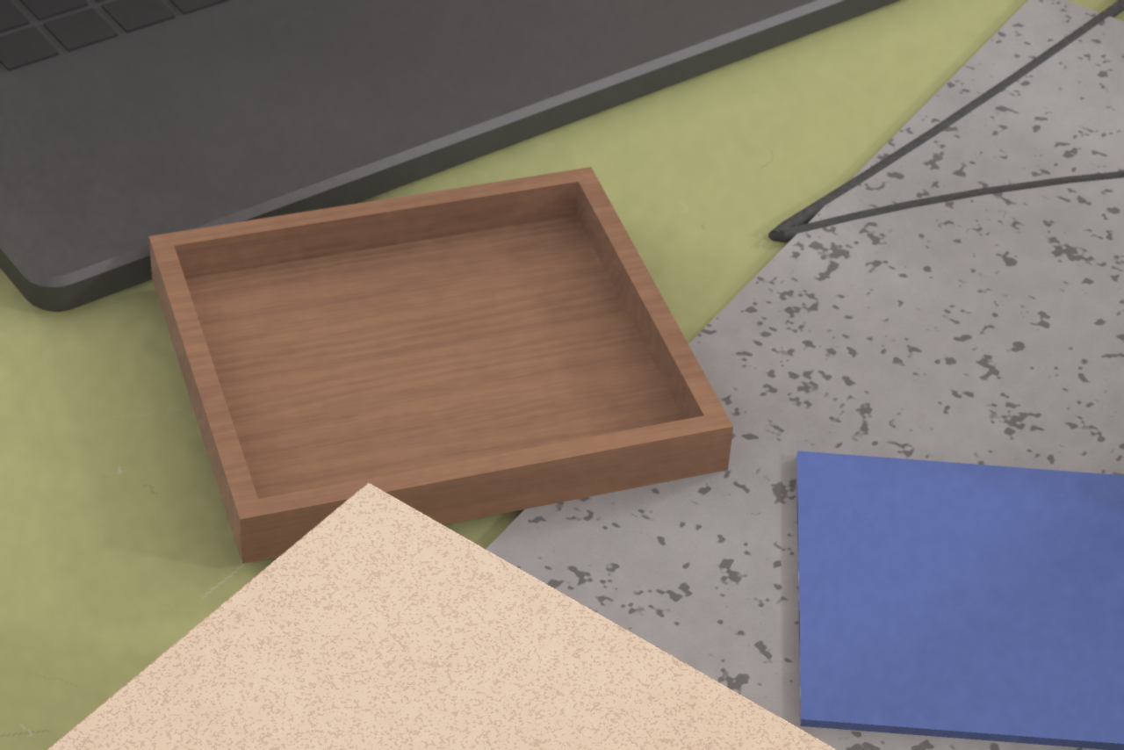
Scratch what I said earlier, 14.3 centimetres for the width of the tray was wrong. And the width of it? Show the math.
Depth ≈ 63.3 cm
Edges: (190, 401), (668, 308)
Apparent span = √((668 − 190)² + (401 − 308)²) = 487 px
Focal length ≈ 2510 px
Real span = depth × apparent span / focal length = 63.3 × 487 / 2510 = 12.3 cm
